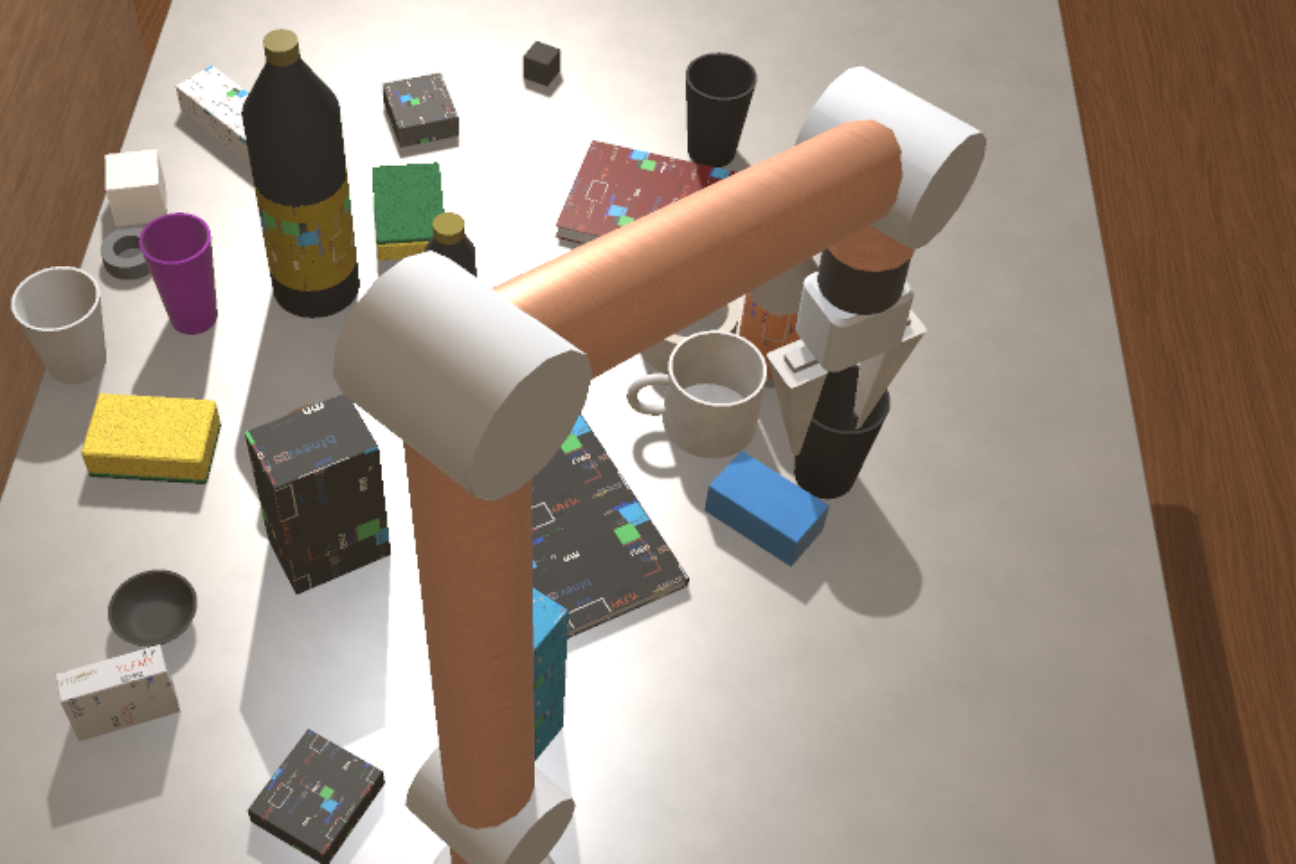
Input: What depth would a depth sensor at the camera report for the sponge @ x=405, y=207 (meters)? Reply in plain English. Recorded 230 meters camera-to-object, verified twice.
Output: That 230 meters doesn't fit this picture. I'd estimate 1.66 meters.
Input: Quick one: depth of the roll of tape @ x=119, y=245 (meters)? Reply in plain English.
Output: I'd say 1.65 meters.
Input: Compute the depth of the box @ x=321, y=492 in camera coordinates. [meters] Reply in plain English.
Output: Around 1.32 meters.
